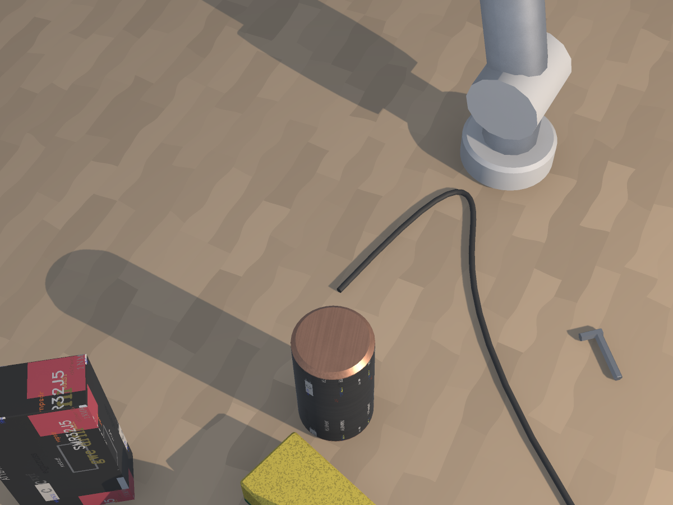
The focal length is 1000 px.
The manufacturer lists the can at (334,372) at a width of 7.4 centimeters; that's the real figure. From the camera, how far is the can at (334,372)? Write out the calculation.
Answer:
True size ≈ 7.4 cm (from the question)
Endpoints: (294, 373), (374, 373)
Size in the image = 374 − 294 = 80 px
Depth = focal length × true size / size in the image = 1000 × 7.4 / 80 = 92.5 cm
